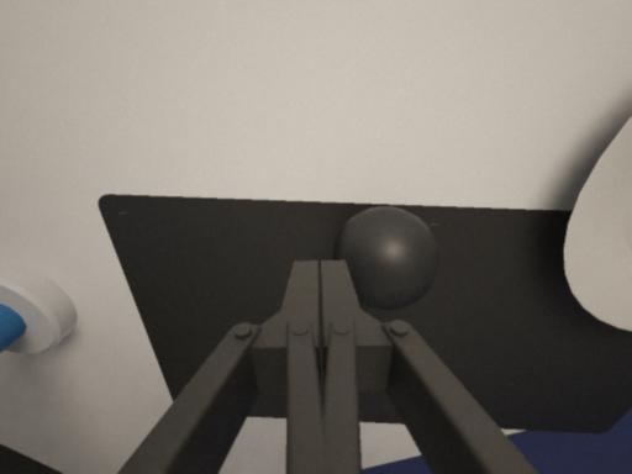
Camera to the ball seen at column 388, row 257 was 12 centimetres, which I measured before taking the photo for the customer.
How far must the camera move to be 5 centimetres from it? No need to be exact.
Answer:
7 centimetres
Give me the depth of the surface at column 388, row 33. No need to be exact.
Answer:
12 centimetres
